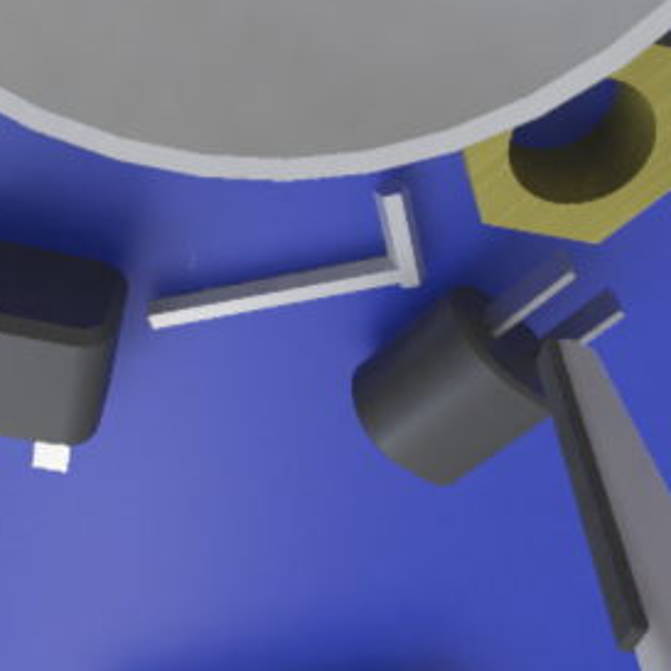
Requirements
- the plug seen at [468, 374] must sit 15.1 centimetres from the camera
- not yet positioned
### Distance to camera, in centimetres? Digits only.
13.8

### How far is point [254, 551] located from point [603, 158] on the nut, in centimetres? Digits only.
13

